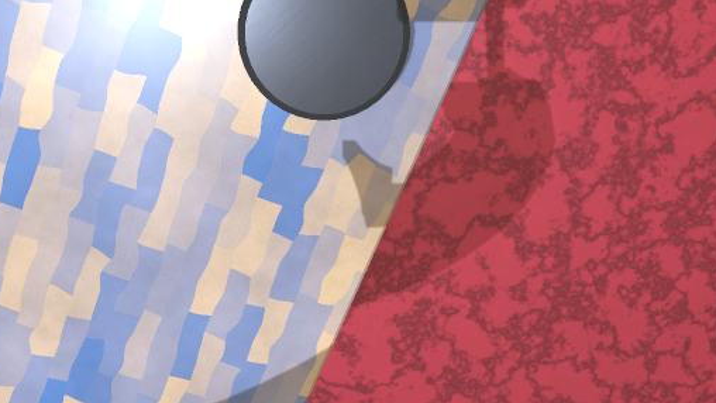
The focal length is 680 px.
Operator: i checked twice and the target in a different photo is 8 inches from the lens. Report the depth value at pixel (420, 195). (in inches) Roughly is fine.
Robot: Estimated at 50 inches.
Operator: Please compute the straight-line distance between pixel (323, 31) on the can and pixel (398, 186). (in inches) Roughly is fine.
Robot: Estimated: 4 inches.
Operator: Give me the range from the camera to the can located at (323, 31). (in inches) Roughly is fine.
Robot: 13 inches, roughly.
